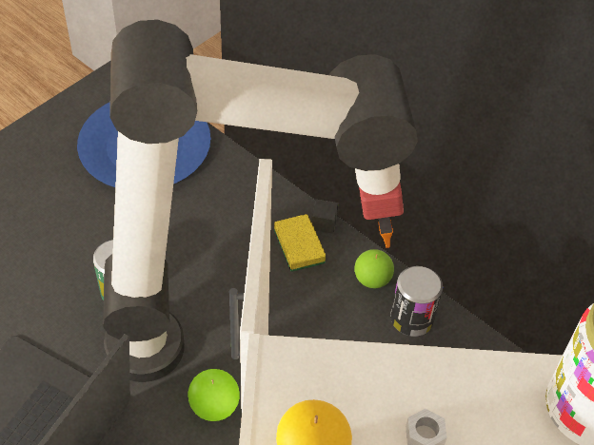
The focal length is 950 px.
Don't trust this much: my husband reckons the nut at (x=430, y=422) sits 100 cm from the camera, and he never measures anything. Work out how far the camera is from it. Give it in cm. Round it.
85

